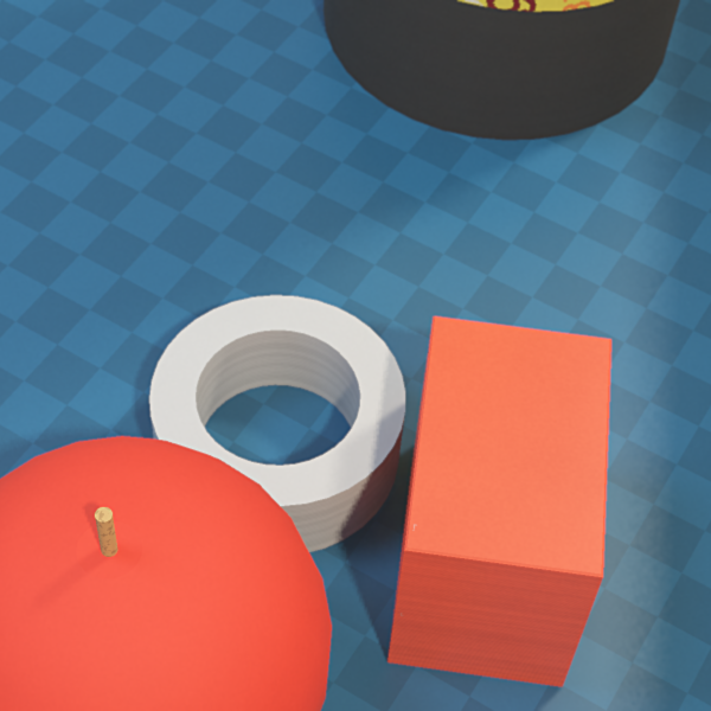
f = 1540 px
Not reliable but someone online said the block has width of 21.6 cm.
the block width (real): 3.3 cm
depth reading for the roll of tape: 31.5 cm
